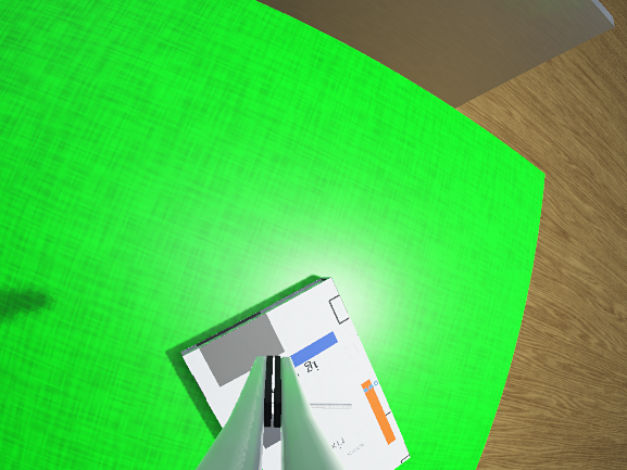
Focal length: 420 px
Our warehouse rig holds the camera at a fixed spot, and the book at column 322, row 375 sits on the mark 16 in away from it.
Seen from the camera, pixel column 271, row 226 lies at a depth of 16.8 in.
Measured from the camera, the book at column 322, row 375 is 16 in away.
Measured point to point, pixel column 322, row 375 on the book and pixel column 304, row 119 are 10.8 in apart.
